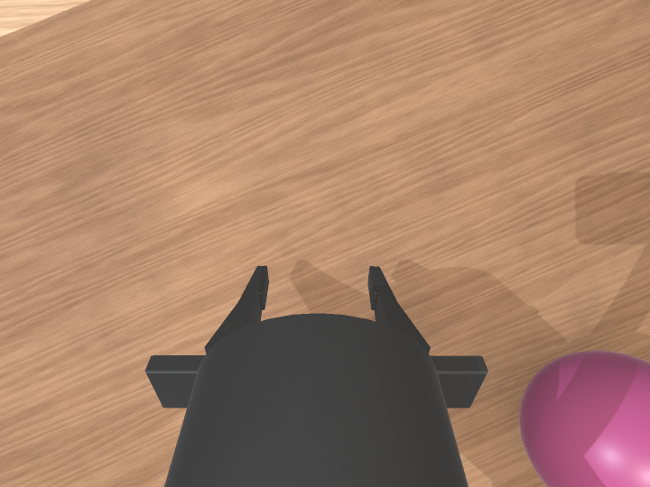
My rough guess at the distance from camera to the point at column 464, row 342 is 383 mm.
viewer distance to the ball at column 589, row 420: 133 mm
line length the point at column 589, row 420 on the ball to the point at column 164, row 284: 175 mm
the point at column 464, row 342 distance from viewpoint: 180 mm
